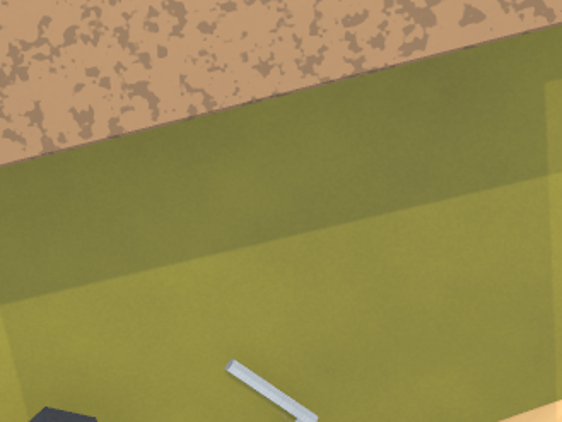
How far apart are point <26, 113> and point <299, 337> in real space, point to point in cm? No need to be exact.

9cm

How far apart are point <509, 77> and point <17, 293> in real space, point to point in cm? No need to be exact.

11cm

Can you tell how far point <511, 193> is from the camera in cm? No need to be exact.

23cm

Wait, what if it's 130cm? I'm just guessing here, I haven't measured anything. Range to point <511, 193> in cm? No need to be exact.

23cm

